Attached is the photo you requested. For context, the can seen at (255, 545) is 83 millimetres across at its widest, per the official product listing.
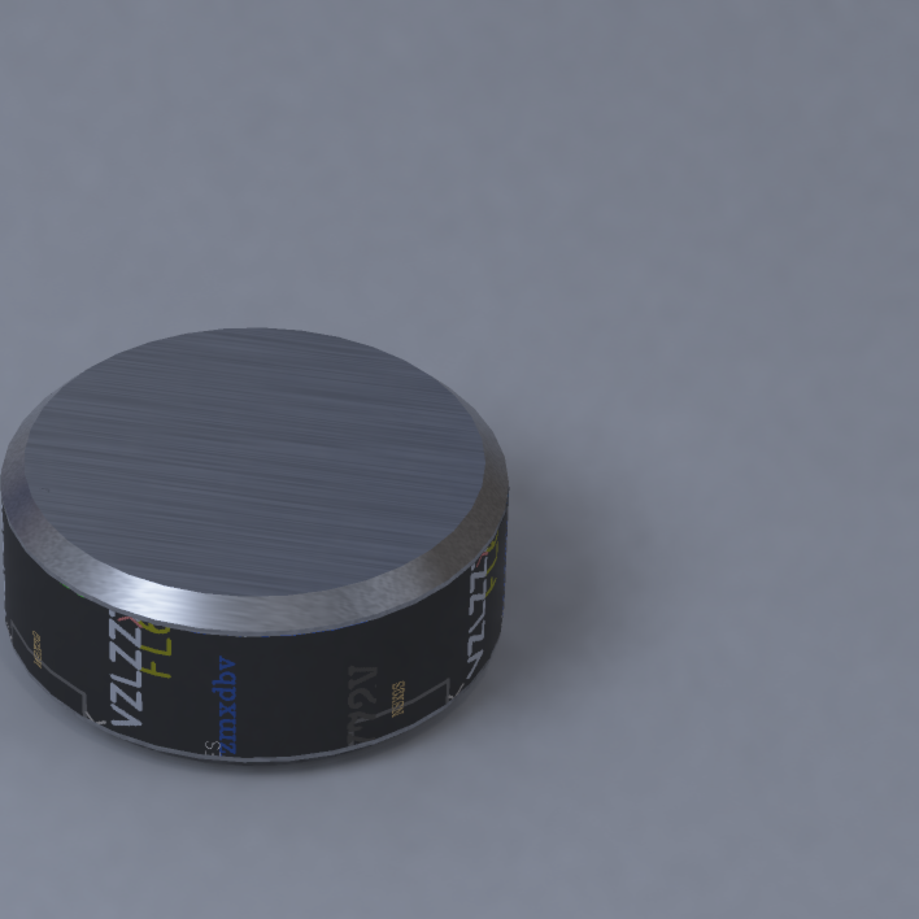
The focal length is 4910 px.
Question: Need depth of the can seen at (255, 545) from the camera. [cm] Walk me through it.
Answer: True span ≈ 8.3 cm, as given
Edges: (3, 546), (505, 546)
Span in the image = 505 − 3 = 502 px
Depth = focal length × true span / span in the image = 4910 × 8.3 / 502 = 81.2 cm
